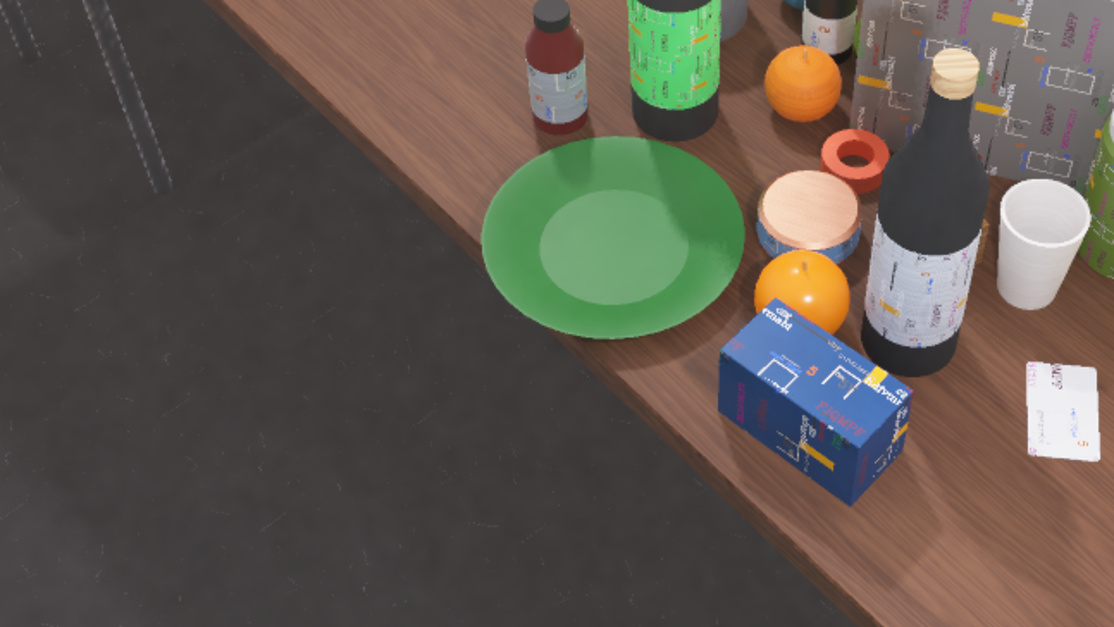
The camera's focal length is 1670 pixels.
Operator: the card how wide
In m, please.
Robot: 0.053 meters
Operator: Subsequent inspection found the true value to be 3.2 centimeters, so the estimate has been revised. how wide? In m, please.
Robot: 0.032 meters
